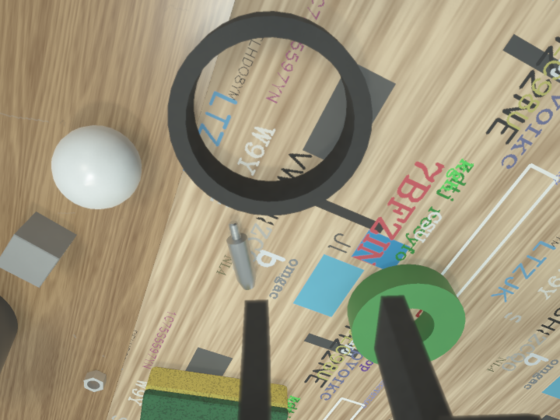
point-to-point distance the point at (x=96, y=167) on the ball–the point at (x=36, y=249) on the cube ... 7 centimeters.
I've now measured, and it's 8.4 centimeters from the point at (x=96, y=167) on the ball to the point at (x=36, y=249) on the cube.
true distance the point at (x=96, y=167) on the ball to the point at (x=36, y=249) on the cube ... 8.4 centimeters.
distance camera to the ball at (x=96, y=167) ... 22.9 centimeters.
